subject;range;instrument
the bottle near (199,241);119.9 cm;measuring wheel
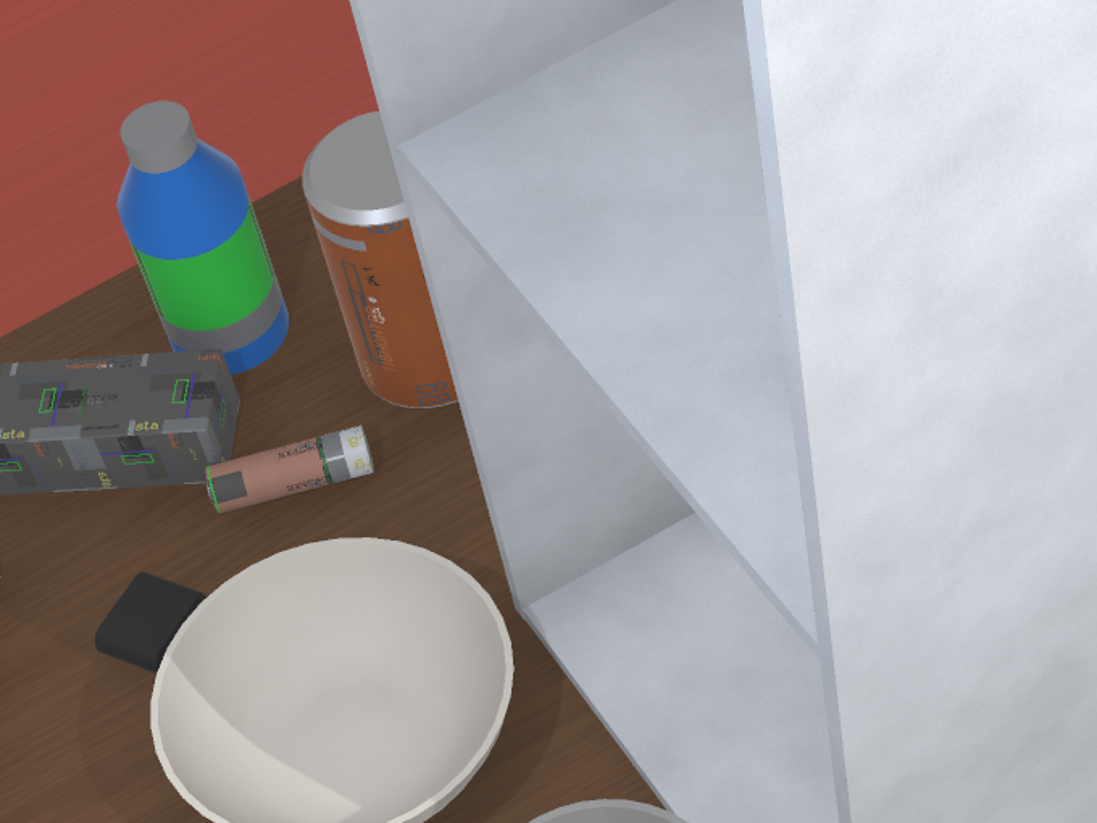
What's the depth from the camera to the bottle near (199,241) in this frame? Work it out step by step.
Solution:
Distance from the camera ≈ 119.9 cm, as given
Answer: 119.9 cm
